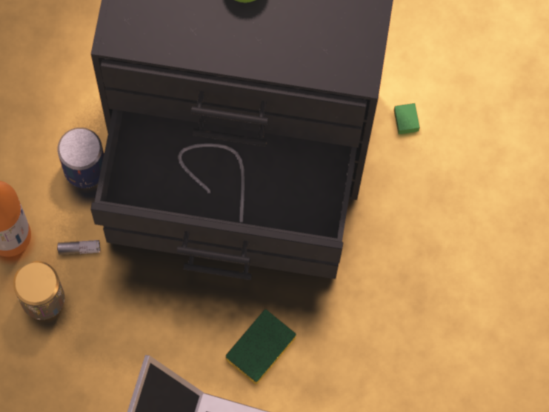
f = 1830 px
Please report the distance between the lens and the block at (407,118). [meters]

Roughly 3.13 m

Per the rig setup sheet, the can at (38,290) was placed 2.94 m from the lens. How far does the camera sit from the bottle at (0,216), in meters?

Roughly 2.88 m

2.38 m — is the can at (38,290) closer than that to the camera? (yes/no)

No

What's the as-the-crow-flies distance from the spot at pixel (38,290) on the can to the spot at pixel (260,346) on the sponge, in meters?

Roughly 0.37 m

